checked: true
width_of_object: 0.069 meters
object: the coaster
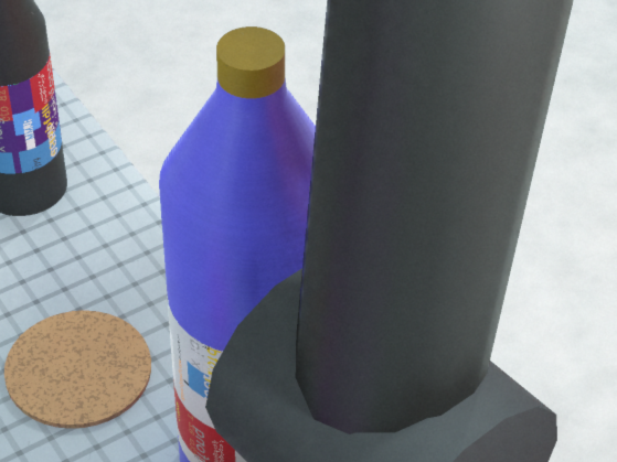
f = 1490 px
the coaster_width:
0.069 meters
